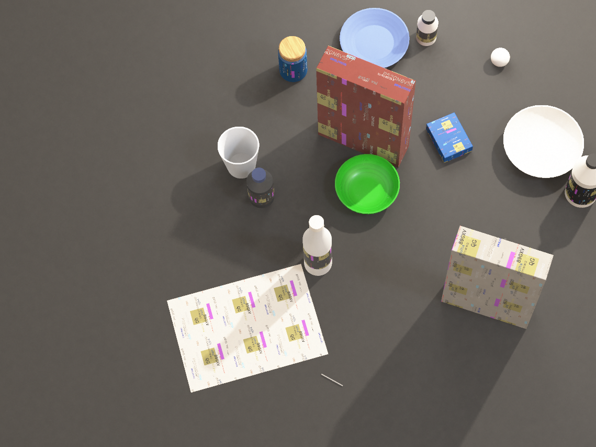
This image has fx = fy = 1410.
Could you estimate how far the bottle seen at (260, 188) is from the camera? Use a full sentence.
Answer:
The bottle seen at (260, 188) sits 3.01 m from the camera.
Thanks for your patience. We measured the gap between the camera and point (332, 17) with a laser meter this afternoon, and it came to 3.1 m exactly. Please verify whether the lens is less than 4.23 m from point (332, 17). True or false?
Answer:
True
